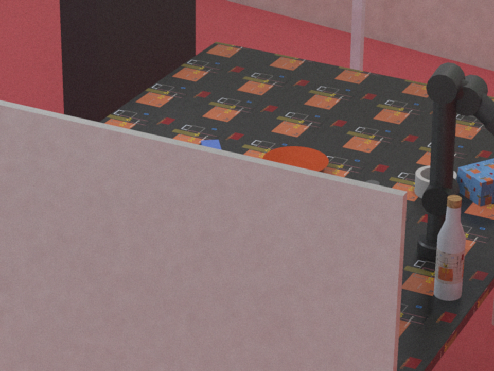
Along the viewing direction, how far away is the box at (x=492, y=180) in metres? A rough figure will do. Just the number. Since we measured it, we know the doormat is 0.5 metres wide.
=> 4
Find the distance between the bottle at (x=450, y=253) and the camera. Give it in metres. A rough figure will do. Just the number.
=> 3.6
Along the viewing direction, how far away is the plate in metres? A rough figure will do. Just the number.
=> 4.2
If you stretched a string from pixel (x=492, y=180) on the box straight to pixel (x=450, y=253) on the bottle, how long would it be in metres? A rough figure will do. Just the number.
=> 0.5
